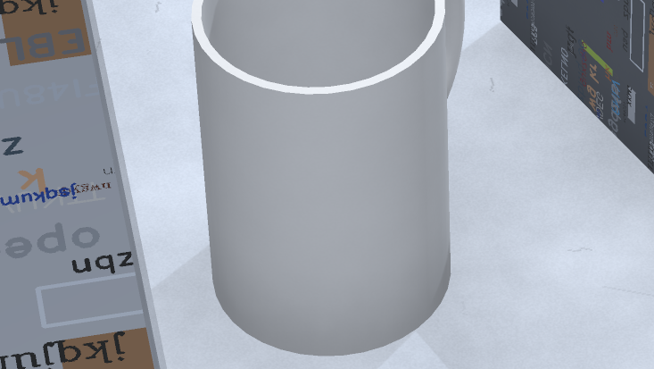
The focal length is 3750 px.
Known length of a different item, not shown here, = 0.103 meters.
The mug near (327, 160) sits 1.116 meters from the camera.
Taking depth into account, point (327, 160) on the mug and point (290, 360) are 0.085 meters apart.
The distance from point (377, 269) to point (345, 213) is 0.028 meters.
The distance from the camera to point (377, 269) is 1.152 meters.
